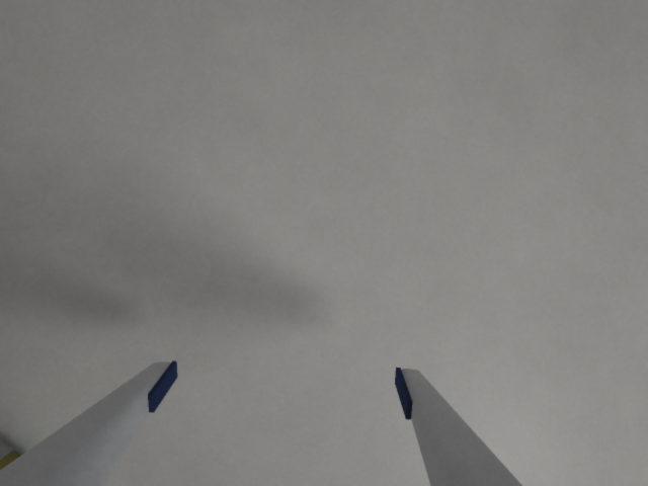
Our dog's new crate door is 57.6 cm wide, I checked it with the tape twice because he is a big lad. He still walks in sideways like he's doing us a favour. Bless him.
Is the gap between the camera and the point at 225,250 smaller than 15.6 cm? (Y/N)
N.
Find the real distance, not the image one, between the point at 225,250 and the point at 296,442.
~9.2 cm.
